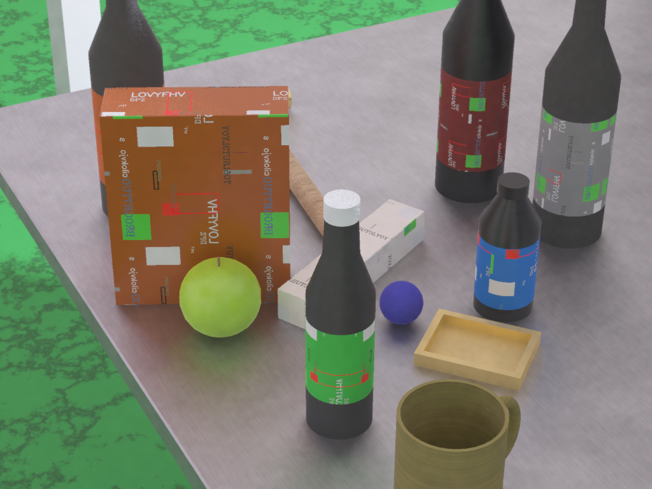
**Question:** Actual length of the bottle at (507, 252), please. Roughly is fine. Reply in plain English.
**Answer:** The span of the bottle at (507, 252) along its longest direction is 15 centimetres.

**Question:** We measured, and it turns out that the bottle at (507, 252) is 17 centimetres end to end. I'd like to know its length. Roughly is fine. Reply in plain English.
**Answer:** The overall length of the bottle at (507, 252) works out to 17 centimetres.

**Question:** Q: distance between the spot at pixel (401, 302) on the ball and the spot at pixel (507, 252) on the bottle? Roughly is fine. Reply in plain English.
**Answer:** The spot at pixel (401, 302) on the ball and the spot at pixel (507, 252) on the bottle are 13 centimetres apart.

